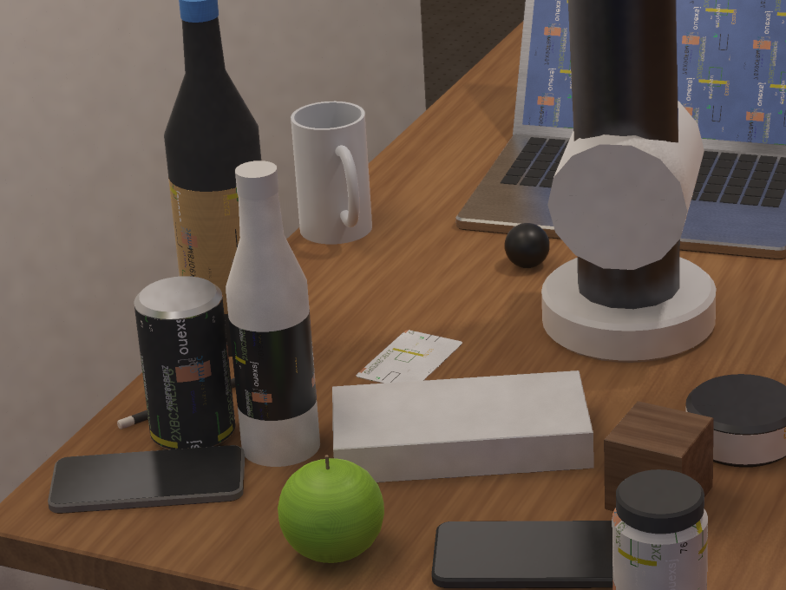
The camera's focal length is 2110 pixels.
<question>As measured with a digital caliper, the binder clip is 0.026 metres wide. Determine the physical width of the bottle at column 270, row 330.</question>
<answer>about 0.06 metres</answer>
